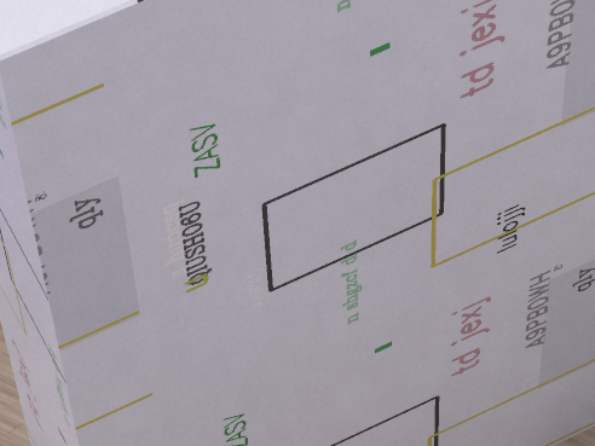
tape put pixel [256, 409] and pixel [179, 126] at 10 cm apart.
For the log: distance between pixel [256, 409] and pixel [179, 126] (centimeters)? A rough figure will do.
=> 10 cm.
